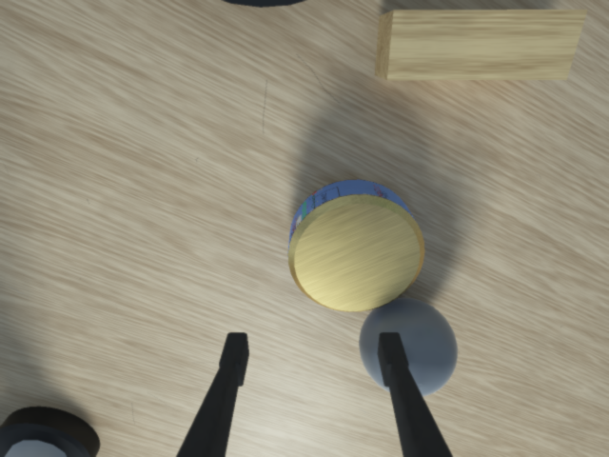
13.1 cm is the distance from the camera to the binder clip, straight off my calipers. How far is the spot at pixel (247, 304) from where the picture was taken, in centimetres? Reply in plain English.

Close to 28.1 centimetres.

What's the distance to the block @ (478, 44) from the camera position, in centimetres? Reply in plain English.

16.9 centimetres from the camera.

